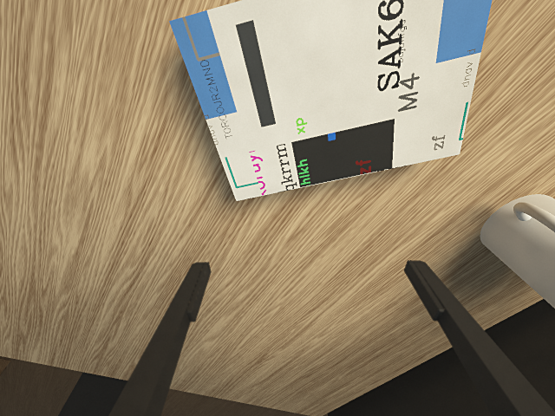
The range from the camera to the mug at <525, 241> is 23.9 cm.
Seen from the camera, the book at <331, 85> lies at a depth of 16.5 cm.
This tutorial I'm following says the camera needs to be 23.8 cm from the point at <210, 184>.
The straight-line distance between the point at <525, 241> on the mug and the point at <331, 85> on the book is 25.3 cm.
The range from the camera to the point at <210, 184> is 24.2 cm.
